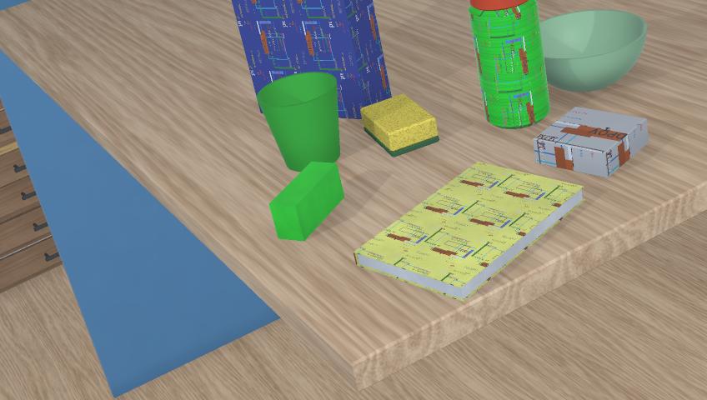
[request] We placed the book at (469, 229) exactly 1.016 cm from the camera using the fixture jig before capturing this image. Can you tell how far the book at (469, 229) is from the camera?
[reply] That 1.016 cm doesn't fit this picture. I'd estimate 1.016 m.
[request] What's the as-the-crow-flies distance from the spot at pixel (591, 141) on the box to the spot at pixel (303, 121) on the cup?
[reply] Around 0.295 m, point to point.
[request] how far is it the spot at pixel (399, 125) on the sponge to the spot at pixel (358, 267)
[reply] ~0.23 m
